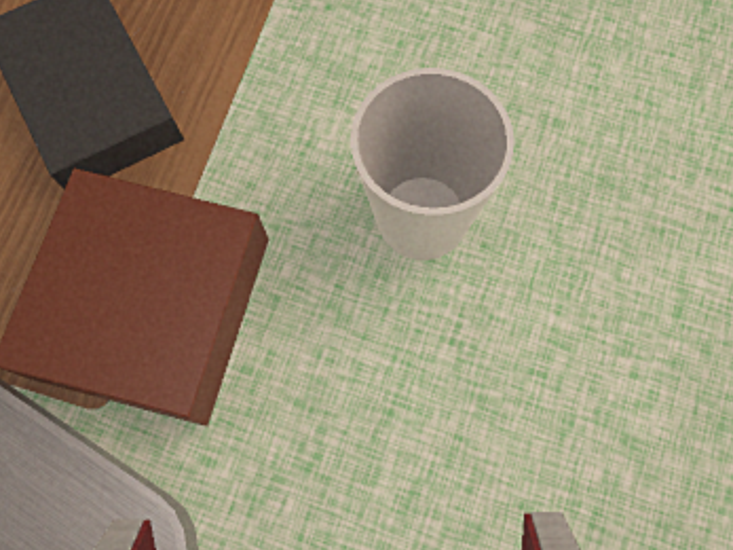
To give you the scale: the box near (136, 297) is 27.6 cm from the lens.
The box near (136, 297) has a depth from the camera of 27.6 cm.
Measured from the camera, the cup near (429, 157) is 30.5 cm away.
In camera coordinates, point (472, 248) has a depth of 31.1 cm.
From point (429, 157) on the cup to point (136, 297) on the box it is 13.2 cm.
